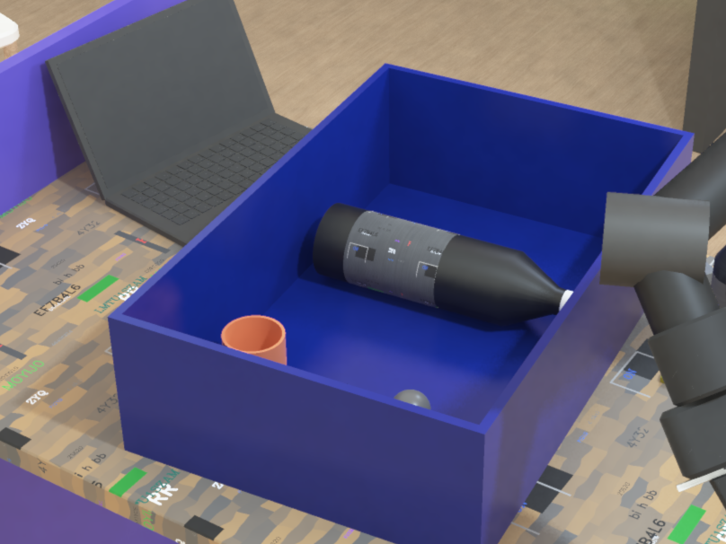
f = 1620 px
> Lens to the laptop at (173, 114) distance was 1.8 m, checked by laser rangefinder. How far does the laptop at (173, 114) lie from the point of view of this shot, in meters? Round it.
1.8
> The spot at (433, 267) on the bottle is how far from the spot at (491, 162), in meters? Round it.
0.2
